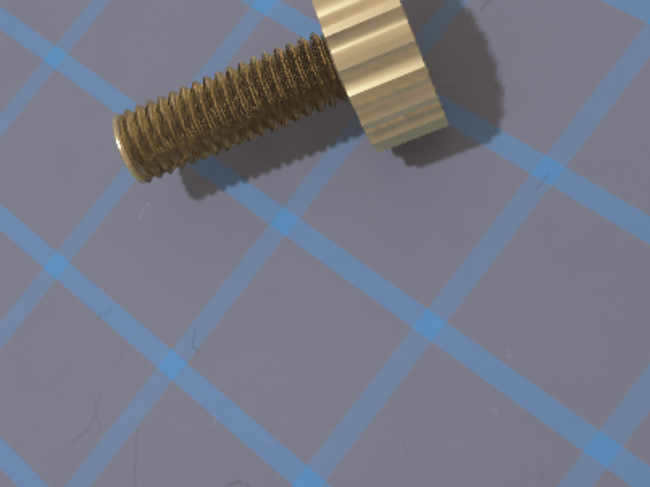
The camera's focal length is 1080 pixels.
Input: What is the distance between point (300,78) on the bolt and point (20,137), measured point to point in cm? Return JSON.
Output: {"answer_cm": 8.1}
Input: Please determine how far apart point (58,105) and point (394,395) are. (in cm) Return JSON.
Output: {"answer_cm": 10.7}
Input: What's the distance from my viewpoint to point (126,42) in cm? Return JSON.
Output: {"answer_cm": 25.2}
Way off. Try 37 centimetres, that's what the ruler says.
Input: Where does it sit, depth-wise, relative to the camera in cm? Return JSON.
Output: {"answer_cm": 37}
